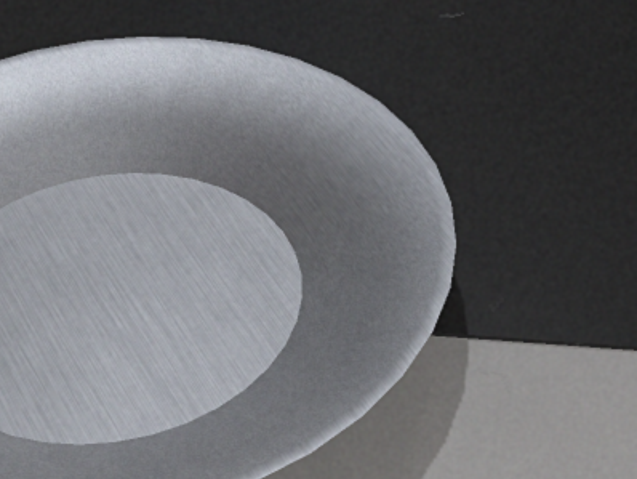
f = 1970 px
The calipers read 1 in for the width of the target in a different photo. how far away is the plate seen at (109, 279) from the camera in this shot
16.5 in

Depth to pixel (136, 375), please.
15.6 in

